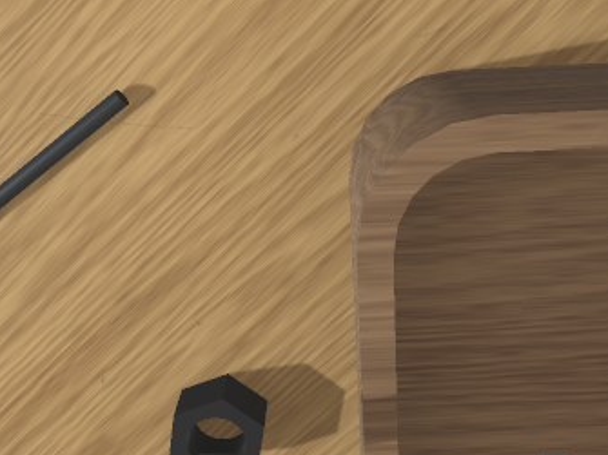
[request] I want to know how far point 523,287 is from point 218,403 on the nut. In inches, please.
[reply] It comes to 3.6 inches.
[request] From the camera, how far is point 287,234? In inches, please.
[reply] Estimated at 8.4 inches.
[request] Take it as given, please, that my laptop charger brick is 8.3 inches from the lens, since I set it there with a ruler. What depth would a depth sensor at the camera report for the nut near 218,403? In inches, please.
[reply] Roughly 8.5 inches.
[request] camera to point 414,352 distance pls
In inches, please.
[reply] Looks like 8.7 inches.
